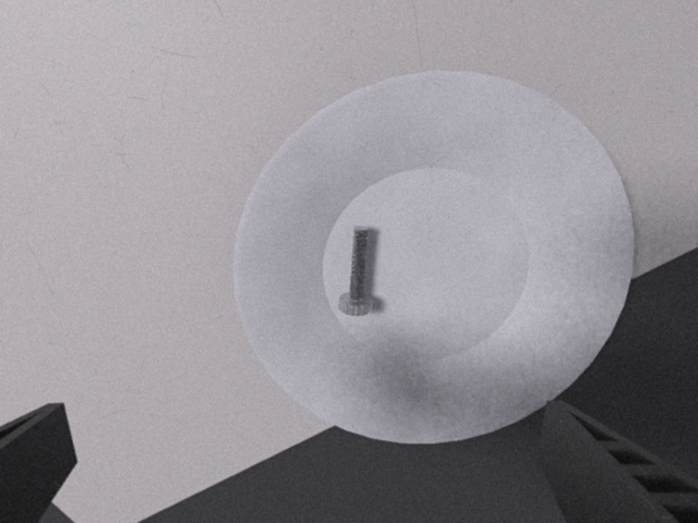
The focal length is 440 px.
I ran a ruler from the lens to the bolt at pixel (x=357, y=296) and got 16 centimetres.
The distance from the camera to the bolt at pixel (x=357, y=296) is 16 centimetres.
